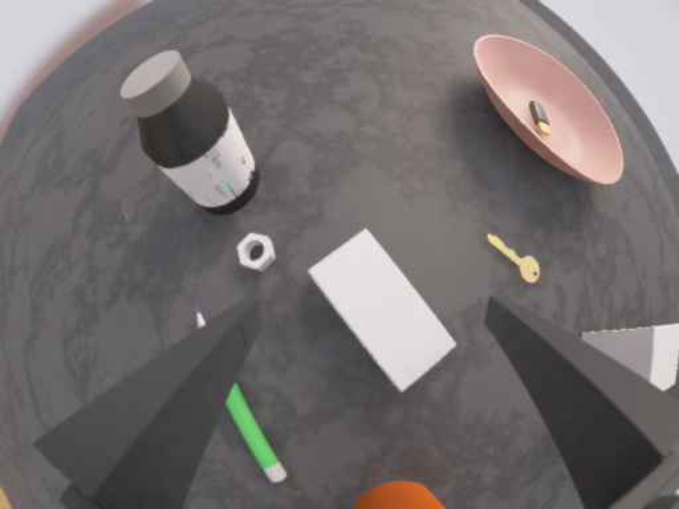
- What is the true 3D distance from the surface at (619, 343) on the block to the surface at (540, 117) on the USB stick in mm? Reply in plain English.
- approx 208 millimeters
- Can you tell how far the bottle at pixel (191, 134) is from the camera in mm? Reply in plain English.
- It's about 95 millimeters away.
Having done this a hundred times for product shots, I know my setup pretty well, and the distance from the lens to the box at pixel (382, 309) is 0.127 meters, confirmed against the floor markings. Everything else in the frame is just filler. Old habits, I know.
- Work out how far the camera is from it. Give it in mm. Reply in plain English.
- According to the information above, 127 millimeters.
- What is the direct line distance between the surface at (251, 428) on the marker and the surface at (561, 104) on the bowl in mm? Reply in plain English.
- It comes to 415 millimeters.
